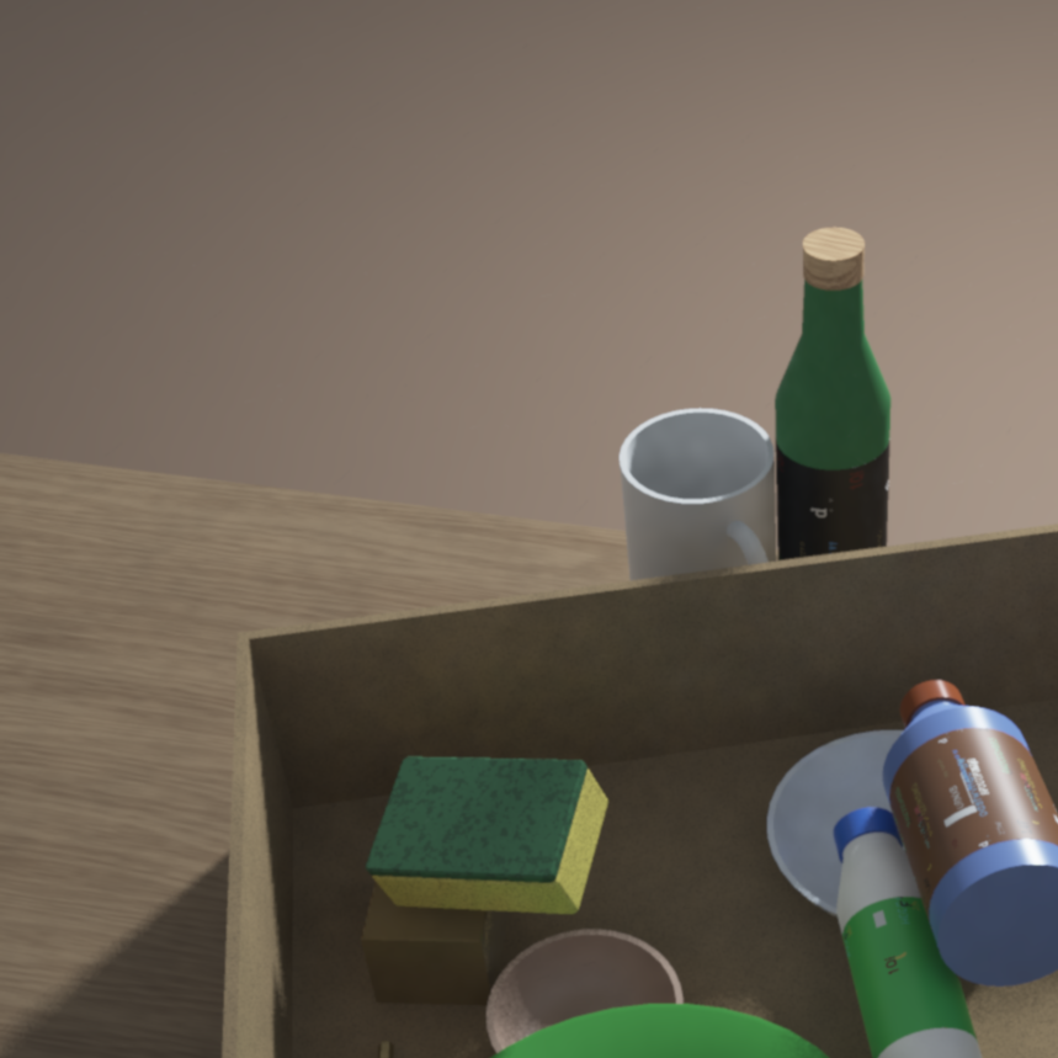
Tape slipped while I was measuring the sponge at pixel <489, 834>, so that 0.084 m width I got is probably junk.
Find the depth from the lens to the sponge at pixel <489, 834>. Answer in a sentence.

Its depth is about 0.84 m.

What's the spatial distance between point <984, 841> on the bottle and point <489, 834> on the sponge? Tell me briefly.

Roughly 0.213 m.

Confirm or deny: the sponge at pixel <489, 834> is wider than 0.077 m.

No.

